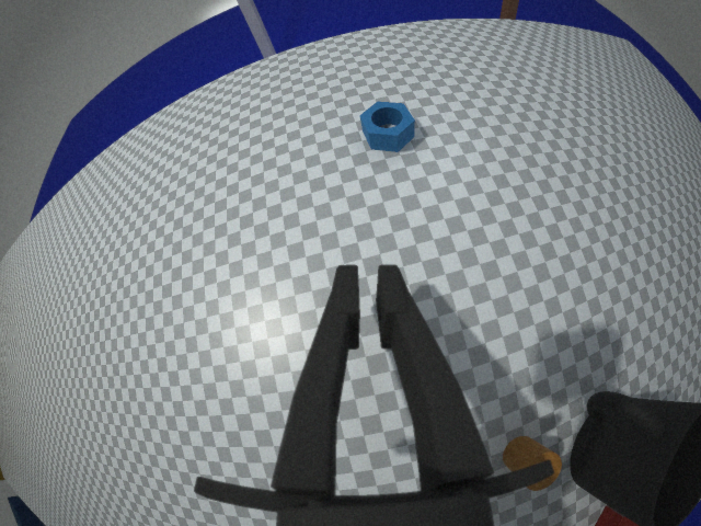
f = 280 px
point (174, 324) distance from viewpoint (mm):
200
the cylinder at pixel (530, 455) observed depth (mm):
107
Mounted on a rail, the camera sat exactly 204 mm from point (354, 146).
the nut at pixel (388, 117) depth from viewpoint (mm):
199
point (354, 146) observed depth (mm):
204
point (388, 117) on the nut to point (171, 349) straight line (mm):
245
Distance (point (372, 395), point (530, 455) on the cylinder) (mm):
96
